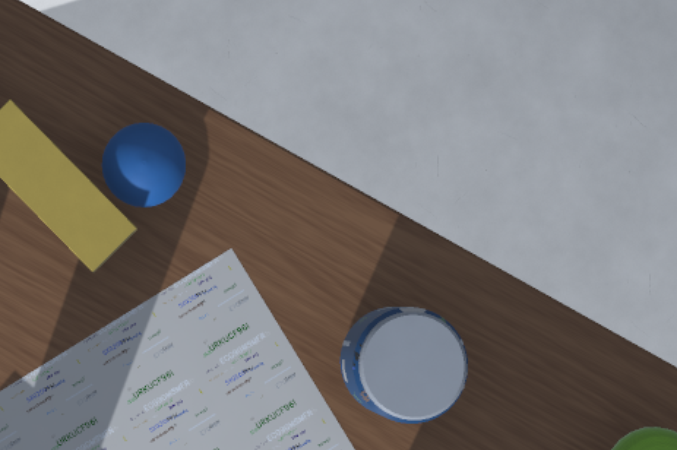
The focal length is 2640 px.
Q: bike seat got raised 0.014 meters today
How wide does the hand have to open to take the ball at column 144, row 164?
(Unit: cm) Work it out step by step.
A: Depth ≈ 175.4 cm
Opposite edges: (103, 165), (184, 165)
Size in pixels = 184 − 103 = 81 px
Real size = depth × size in pixels / focal length = 175.4 × 81 / 2640 = 5.4 cm
